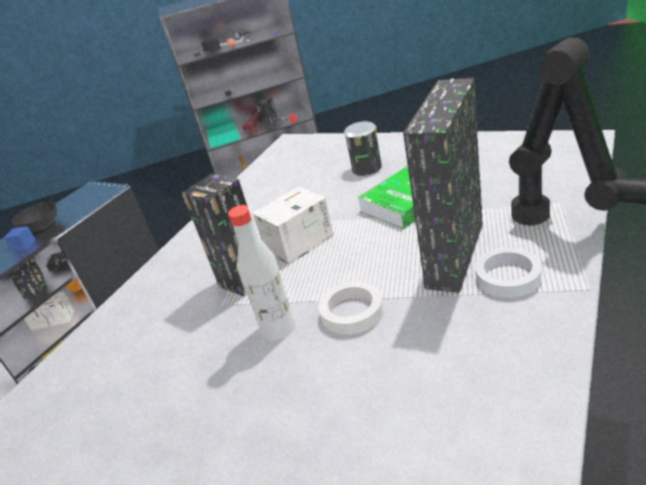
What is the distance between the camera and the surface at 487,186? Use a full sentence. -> The surface at 487,186 sits 46.4 inches from the camera.
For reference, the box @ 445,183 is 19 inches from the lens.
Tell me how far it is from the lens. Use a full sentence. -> The box @ 445,183 is at a depth of 19 inches.
